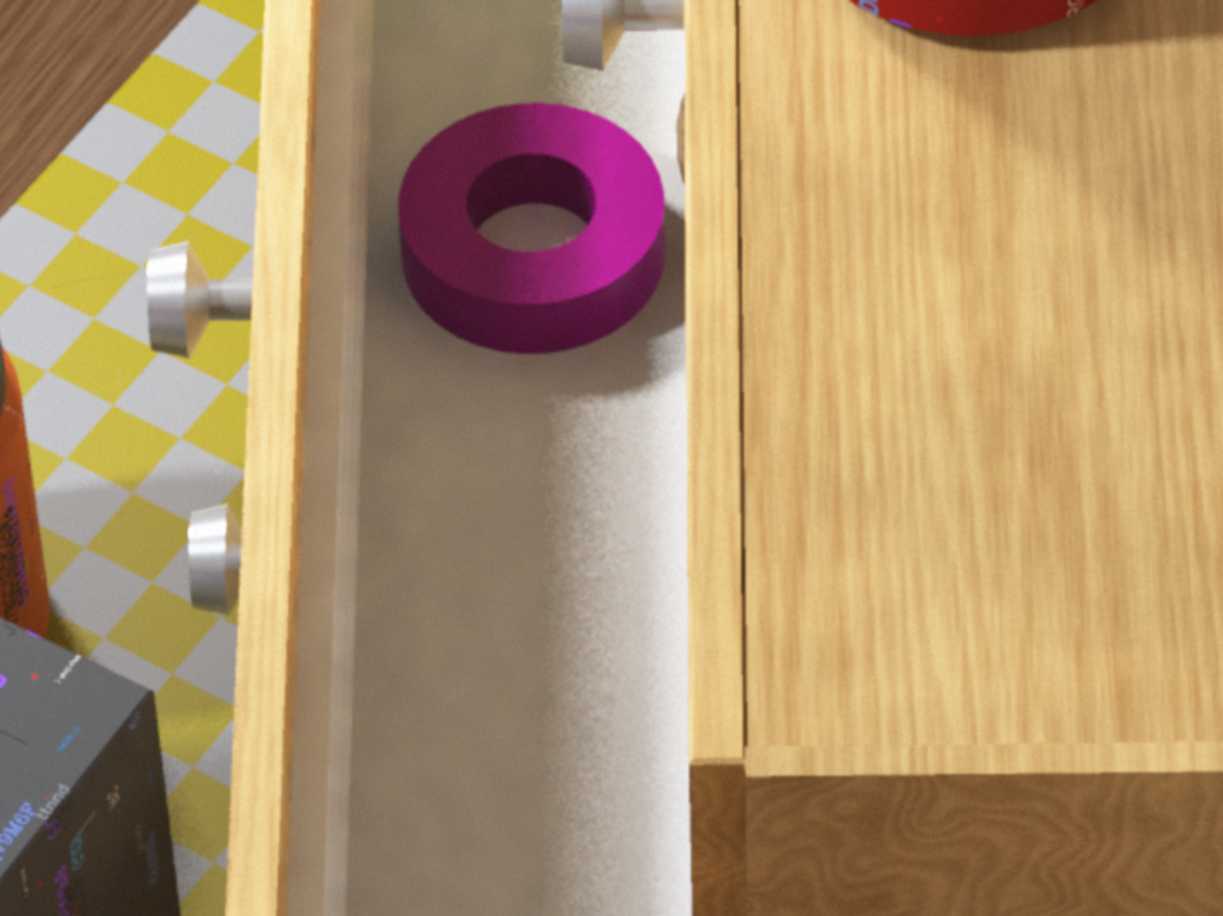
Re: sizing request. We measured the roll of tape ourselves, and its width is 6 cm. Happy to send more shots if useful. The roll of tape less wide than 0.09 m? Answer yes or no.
Yes.

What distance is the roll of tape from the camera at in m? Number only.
1.61

